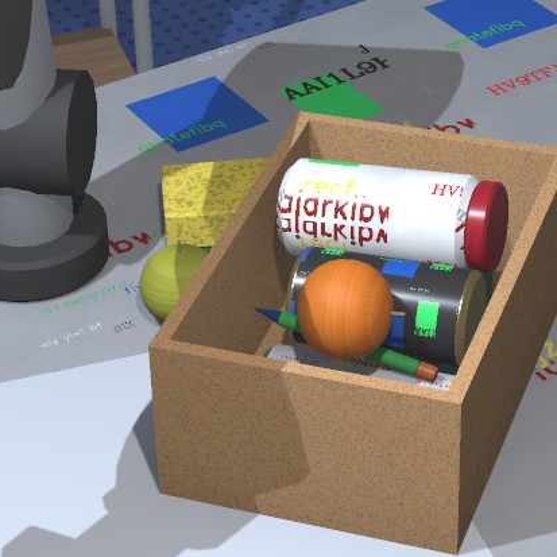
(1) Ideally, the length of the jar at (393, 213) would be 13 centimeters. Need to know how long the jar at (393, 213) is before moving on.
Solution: 15 centimeters
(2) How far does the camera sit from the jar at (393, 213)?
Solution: 146 centimeters
